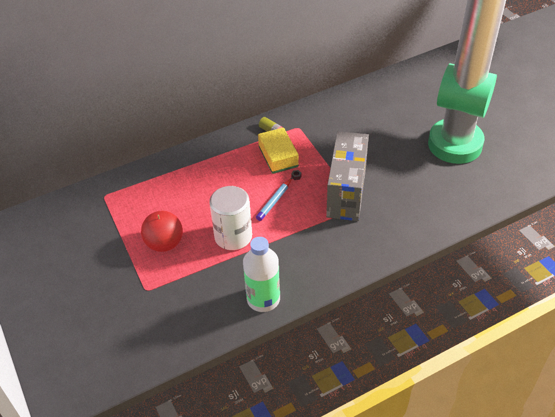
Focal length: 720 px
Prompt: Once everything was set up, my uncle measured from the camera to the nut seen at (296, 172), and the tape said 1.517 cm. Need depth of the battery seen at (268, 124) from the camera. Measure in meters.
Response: Its depth is about 1.593 metres.

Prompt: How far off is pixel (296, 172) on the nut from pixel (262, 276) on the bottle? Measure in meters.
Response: Somewhere around 0.362 metres.

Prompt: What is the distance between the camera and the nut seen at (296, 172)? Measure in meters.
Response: About 1.517 metres, going by the photo. Is 1.517 cm a typo?

